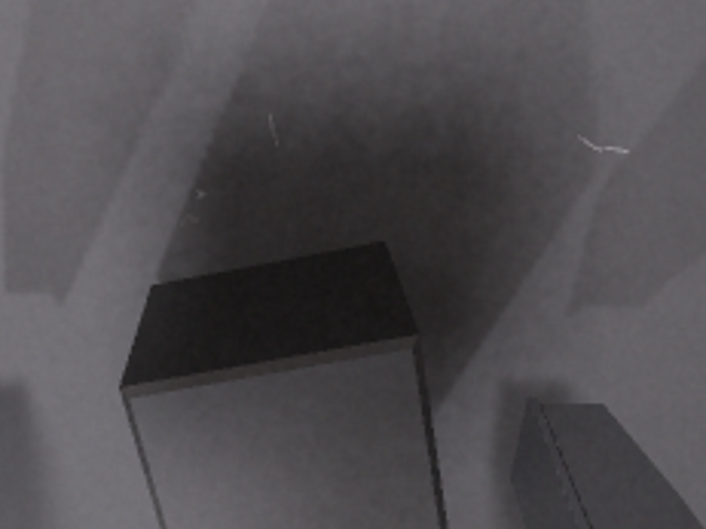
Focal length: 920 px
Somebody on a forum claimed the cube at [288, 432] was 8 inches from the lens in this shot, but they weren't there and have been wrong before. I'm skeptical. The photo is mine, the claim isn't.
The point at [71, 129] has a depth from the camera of 4.4 inches.
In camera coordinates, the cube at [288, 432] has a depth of 3.7 inches.
